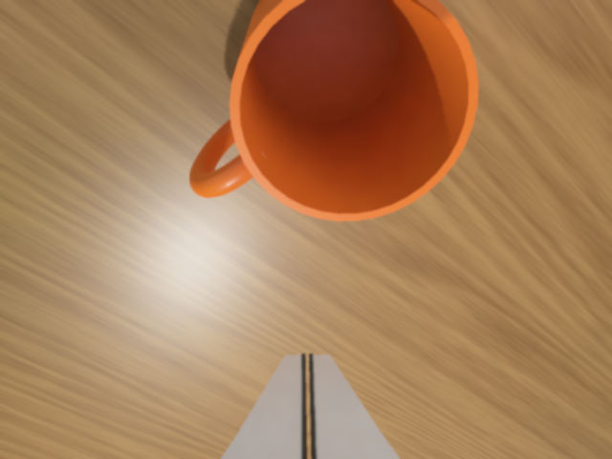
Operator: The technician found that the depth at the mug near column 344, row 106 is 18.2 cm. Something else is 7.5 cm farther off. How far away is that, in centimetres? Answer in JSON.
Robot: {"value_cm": 25.7}
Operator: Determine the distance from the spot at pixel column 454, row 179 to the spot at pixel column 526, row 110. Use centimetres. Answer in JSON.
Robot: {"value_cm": 3.9}
